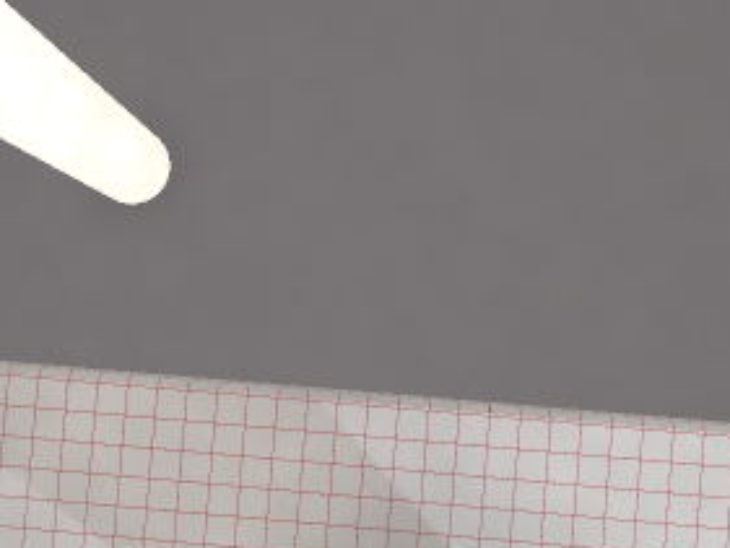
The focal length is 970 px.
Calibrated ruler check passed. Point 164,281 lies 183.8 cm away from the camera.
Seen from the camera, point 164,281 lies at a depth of 183.8 cm.
